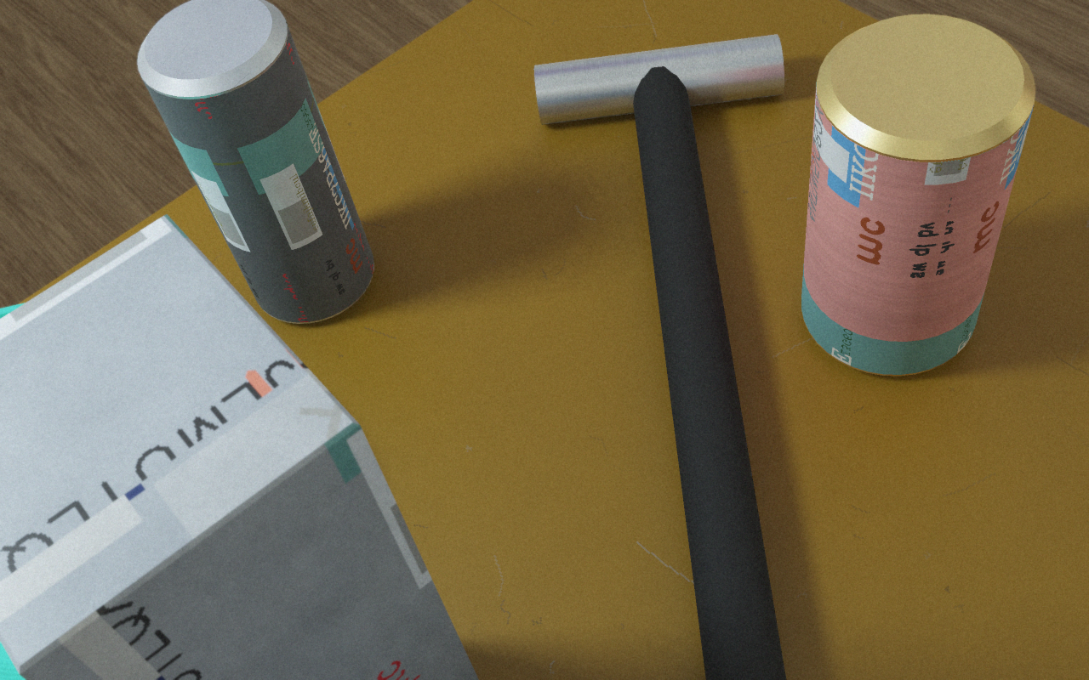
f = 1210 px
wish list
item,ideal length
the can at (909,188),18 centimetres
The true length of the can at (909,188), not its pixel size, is 13.2 centimetres.
